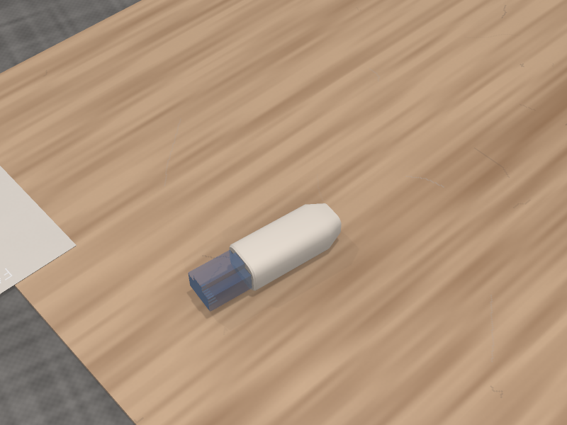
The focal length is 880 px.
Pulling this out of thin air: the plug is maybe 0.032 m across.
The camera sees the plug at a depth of 0.26 m.
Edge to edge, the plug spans 0.015 m.
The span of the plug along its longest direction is 0.05 m.
